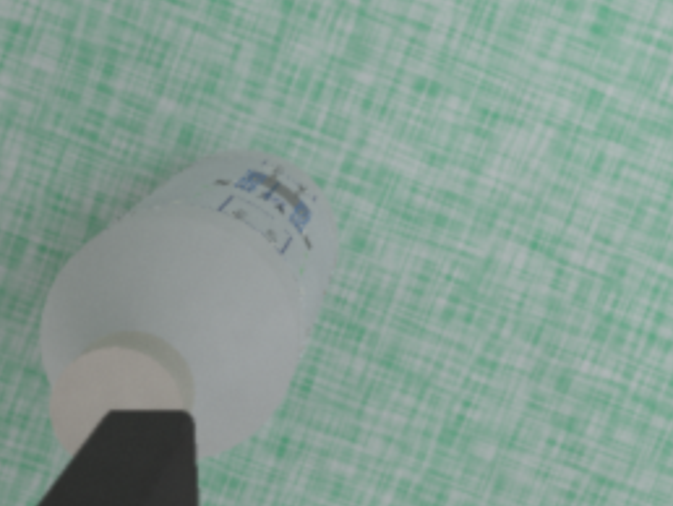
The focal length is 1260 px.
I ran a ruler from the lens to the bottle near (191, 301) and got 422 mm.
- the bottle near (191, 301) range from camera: 422 mm
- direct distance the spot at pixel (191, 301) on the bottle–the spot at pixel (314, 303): 90 mm
